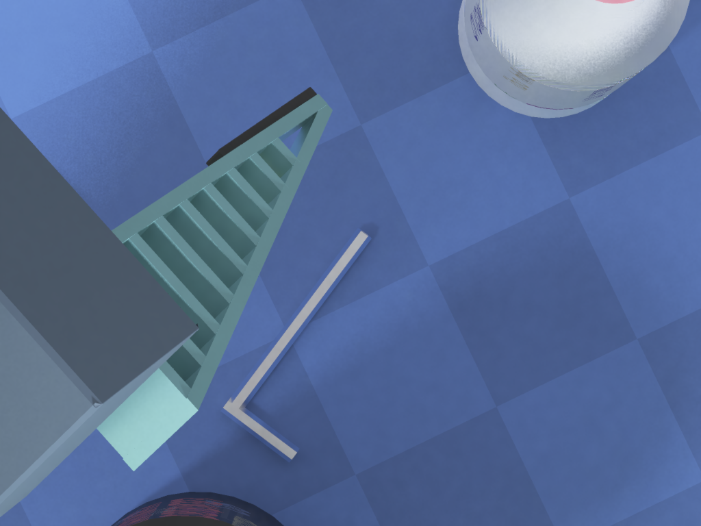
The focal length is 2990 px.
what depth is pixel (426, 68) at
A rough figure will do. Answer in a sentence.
Pixel (426, 68) sits about 39 in away.

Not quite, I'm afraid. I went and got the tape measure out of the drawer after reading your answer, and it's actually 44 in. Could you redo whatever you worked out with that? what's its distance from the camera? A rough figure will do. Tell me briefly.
44 in.

